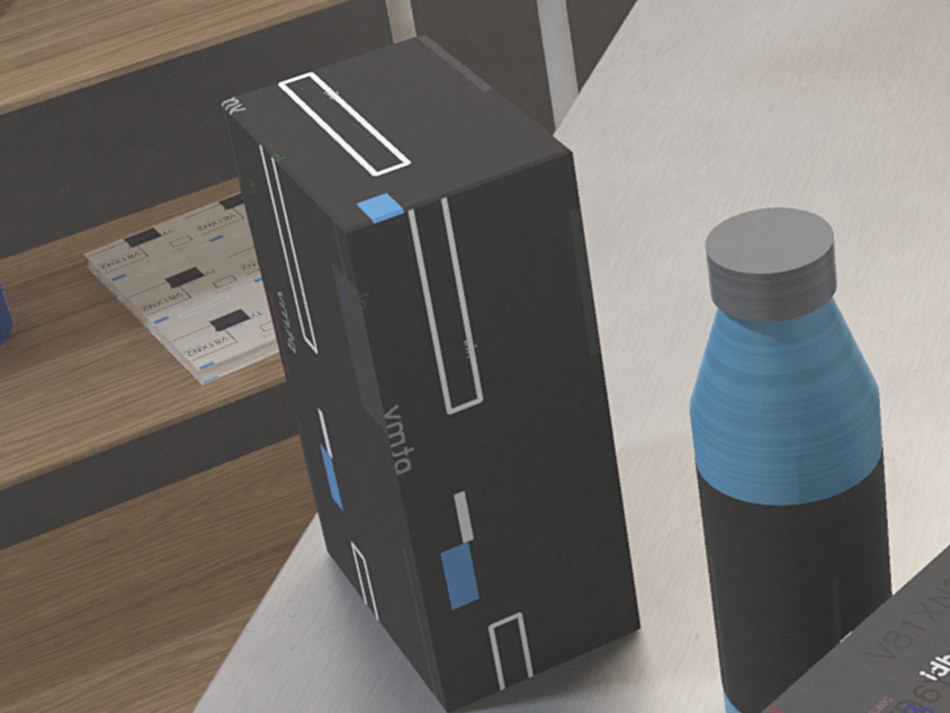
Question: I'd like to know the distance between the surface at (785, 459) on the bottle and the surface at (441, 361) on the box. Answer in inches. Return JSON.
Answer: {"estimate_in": 3.7}

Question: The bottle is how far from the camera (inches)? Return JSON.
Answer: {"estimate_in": 20.8}

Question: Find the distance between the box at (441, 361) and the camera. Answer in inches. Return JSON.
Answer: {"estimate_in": 22.4}

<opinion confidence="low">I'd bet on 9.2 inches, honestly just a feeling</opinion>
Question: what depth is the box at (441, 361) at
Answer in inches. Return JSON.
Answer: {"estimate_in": 22.4}

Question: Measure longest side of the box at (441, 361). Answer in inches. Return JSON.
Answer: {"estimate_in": 7.1}

